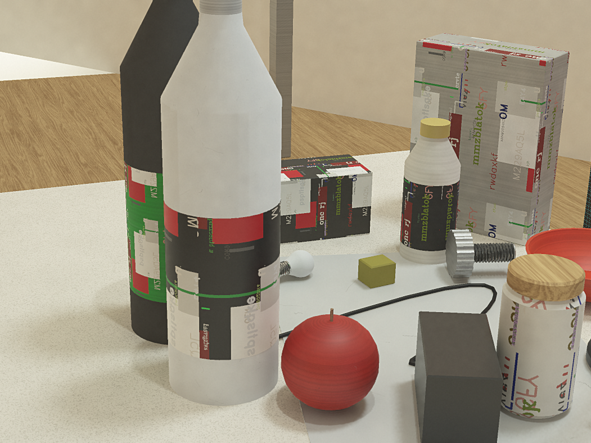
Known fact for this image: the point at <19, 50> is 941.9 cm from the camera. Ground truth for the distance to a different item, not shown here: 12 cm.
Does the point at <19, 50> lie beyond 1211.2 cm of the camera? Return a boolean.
False
